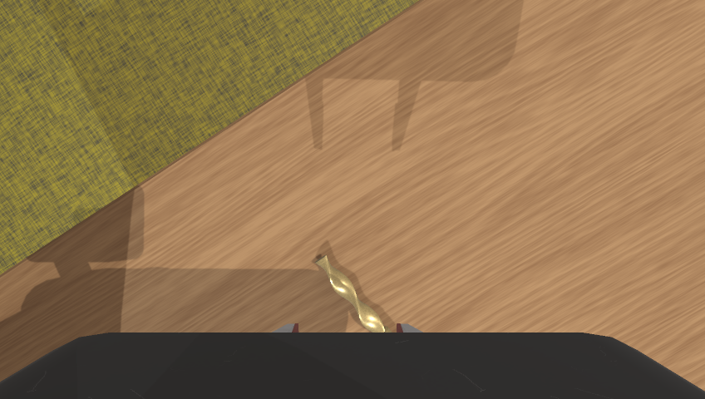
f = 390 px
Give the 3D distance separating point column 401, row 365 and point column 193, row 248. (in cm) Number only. 20
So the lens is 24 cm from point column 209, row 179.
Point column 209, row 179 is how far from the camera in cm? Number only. 24
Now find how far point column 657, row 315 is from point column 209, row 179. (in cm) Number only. 29.7
